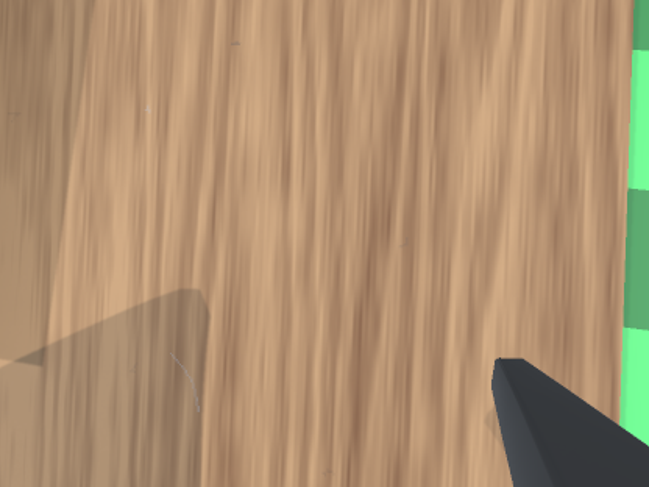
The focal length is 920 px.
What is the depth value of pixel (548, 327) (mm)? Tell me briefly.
Roughly 172 mm from the viewpoint.

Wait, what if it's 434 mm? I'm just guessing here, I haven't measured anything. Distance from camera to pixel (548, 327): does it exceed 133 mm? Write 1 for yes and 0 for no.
1

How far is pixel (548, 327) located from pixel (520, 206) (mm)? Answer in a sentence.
My estimate is 23 mm.

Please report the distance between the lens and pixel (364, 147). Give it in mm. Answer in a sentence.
I'd estimate 176 mm.

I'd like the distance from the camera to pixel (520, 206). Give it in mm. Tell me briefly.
Somewhere near 173 mm.

